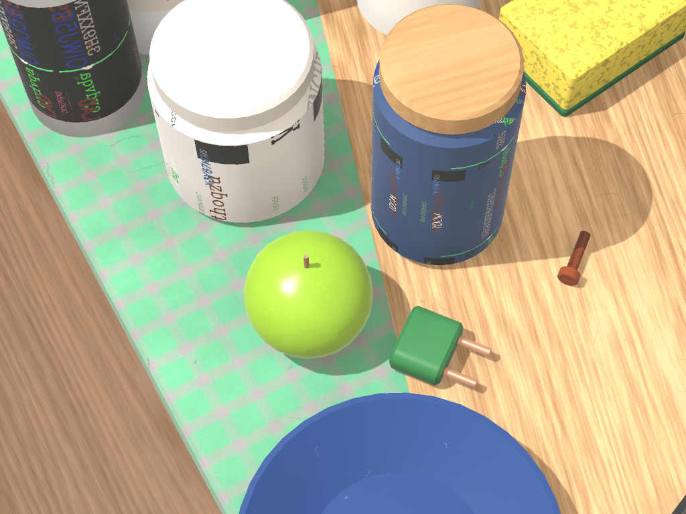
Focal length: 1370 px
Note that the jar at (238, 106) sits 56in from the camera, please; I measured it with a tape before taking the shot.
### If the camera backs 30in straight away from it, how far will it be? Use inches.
86in

